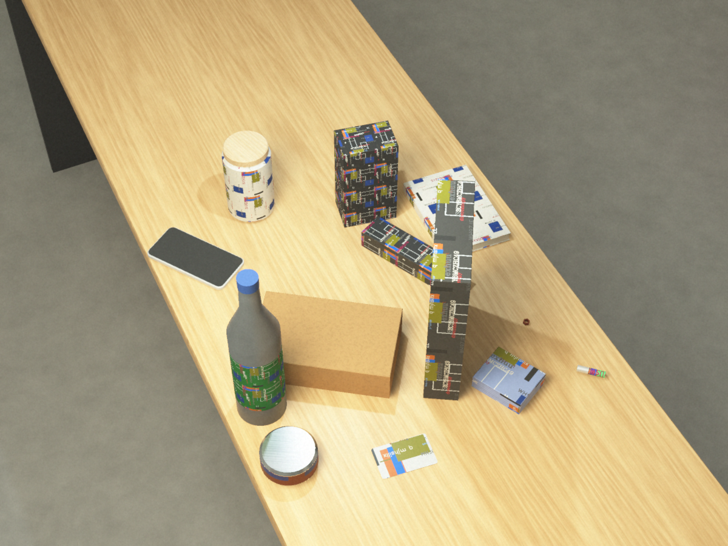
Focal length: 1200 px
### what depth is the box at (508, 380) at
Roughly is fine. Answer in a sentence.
The box at (508, 380) has a depth from the camera of 1.8 meters.

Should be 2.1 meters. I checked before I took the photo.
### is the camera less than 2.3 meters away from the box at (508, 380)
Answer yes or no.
Yes

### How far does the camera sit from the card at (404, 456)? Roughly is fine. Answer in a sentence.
Seen from the camera, the card at (404, 456) lies at a depth of 2 meters.

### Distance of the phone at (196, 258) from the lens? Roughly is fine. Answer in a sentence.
The distance from the camera to the phone at (196, 258) is 2.3 meters.

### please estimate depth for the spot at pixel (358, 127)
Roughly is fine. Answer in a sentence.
The range from the camera to the spot at pixel (358, 127) is 2.3 meters.

